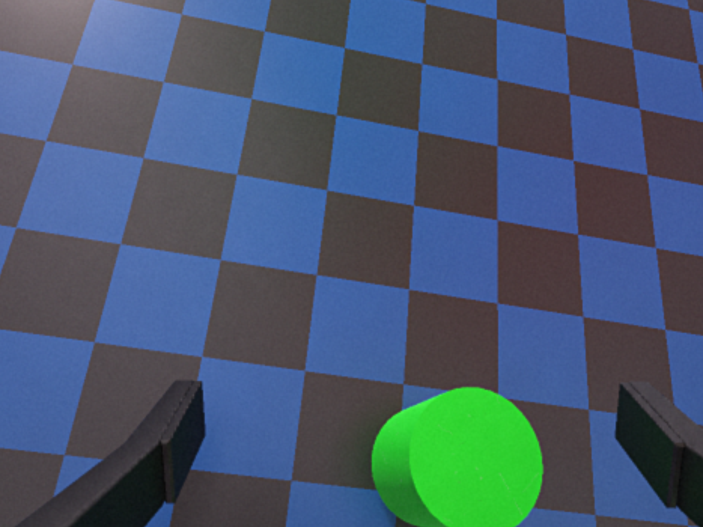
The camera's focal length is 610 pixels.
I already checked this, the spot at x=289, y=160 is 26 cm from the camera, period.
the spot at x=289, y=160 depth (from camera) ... 26 cm
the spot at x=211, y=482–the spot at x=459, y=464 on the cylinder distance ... 8.6 cm
